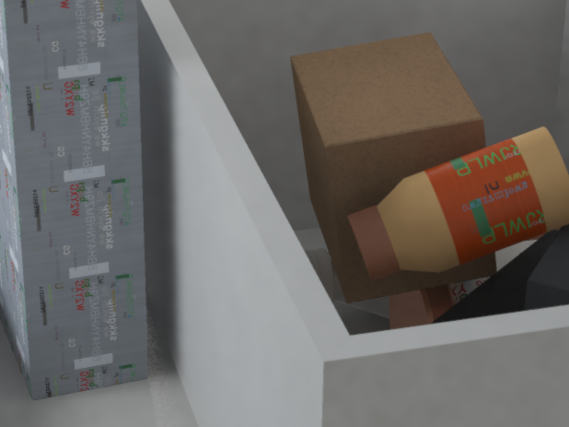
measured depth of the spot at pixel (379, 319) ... 92.3 centimetres.
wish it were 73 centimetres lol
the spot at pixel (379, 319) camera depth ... 92.3 centimetres.
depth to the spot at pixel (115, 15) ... 78 centimetres.
